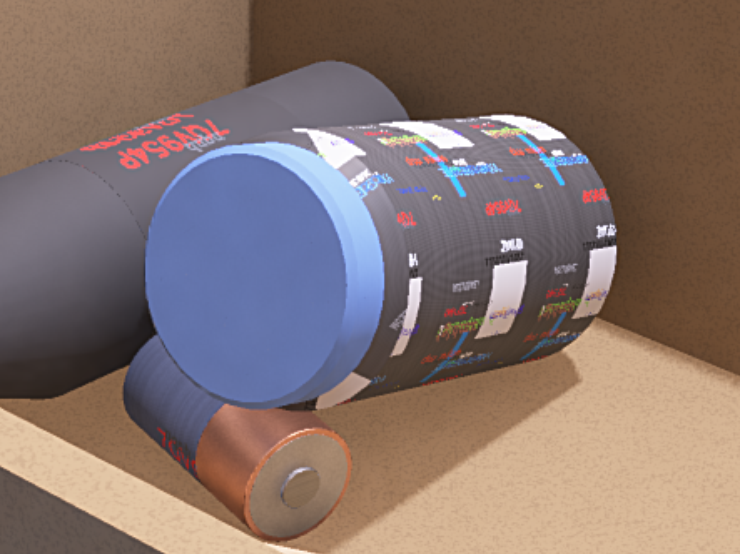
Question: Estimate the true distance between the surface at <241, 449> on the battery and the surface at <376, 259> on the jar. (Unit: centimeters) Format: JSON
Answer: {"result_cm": 7}

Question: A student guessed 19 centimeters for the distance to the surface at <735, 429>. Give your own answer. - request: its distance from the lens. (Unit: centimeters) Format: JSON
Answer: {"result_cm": 70}

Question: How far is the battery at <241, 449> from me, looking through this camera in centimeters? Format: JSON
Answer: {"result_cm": 63}

